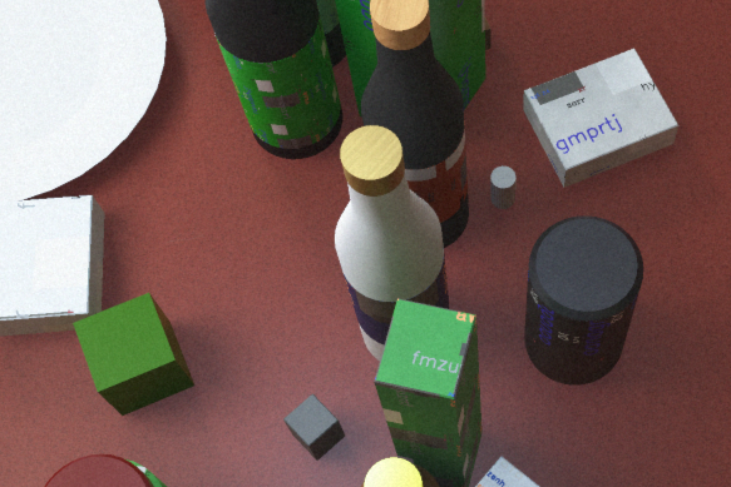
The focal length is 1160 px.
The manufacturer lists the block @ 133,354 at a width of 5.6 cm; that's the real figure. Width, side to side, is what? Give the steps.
Physical size ≈ 5.6 cm (from the question)
There's nothing to calculate: the width is 5.6 cm.
